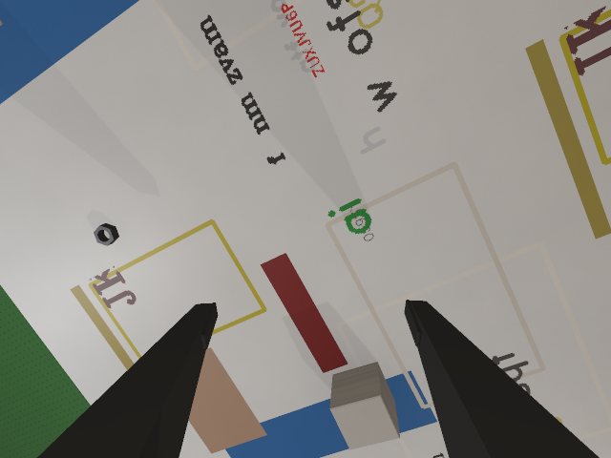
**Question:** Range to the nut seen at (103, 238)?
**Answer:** Roughly 188 millimeters.

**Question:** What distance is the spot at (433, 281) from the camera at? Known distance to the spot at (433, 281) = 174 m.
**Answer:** It looks closer to 174 millimeters, so I'd double-check that 174 m.

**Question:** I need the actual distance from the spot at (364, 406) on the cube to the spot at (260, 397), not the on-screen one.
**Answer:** Roughly 66 millimeters.

